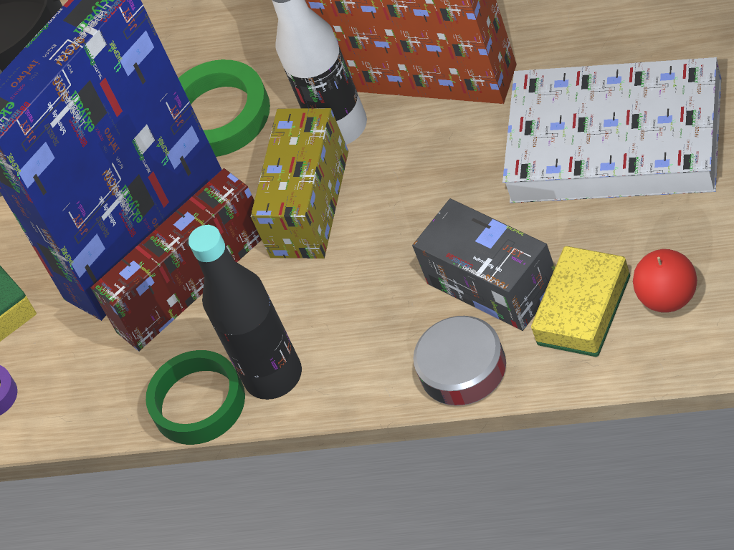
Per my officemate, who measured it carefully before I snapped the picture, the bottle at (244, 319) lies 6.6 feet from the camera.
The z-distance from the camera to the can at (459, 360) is 6.7 feet.
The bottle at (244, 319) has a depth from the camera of 6.6 feet.
